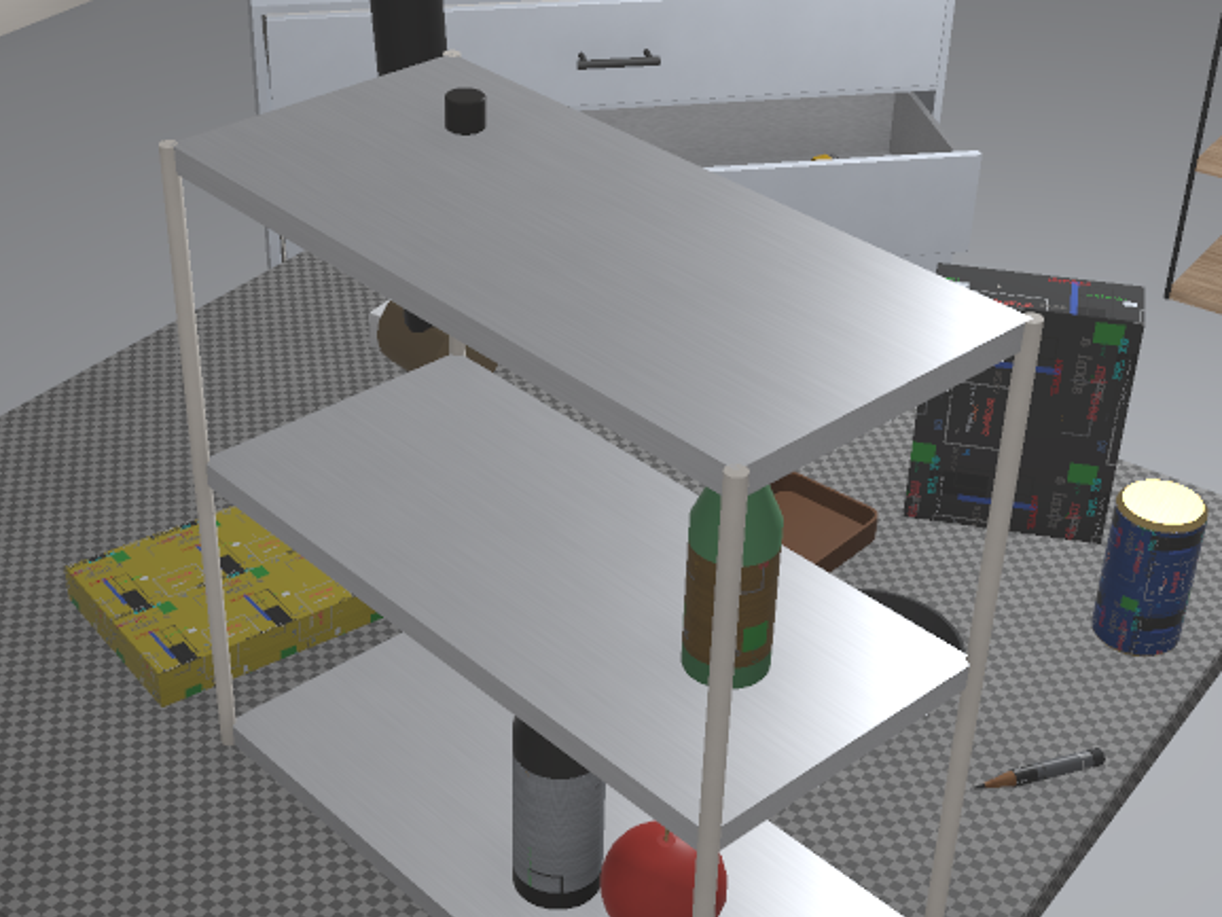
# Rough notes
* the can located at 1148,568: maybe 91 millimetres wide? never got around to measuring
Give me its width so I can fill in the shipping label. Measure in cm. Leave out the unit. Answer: 6.4
